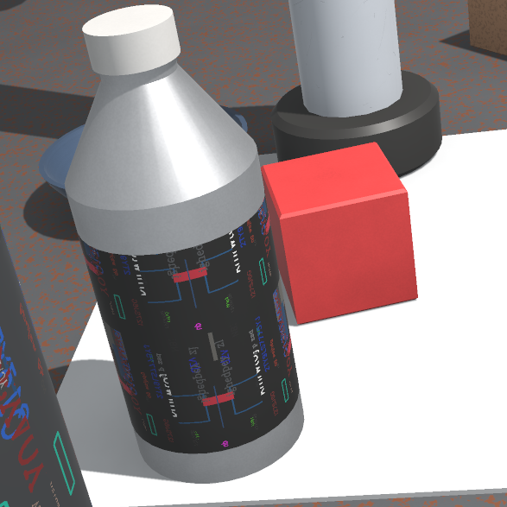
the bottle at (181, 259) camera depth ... 36.9 cm
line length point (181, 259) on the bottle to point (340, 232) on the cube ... 13.1 cm
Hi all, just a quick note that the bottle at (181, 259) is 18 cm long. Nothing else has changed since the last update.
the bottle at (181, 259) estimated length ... 18 cm
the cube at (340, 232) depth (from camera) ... 49.5 cm
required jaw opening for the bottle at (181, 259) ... 6.8 cm
